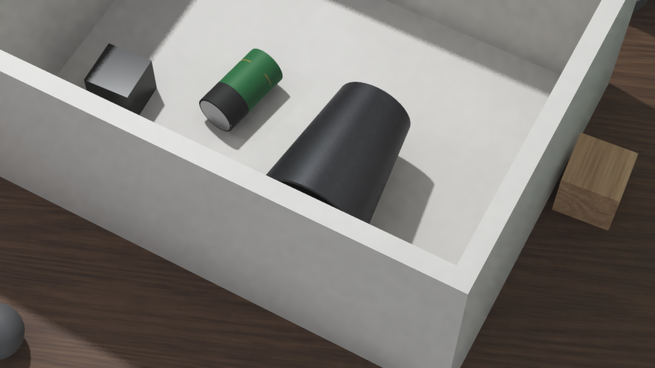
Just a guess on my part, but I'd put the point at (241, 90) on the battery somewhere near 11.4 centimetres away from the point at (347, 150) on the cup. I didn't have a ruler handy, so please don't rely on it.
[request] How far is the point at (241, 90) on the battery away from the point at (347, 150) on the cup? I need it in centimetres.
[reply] 12.3
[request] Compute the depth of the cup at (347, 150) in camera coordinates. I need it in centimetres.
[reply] 92.4
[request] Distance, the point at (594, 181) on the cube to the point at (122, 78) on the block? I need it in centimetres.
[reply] 35.8
